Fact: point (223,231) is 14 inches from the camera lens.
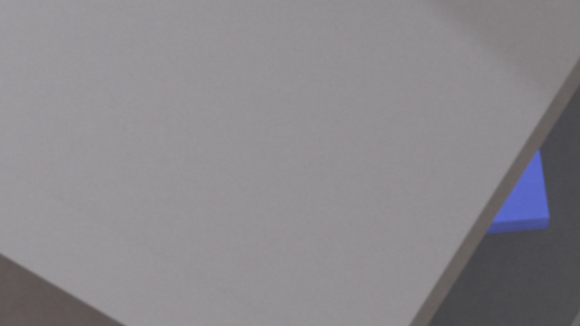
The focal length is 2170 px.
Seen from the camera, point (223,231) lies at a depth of 14 inches.
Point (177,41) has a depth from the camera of 15 inches.
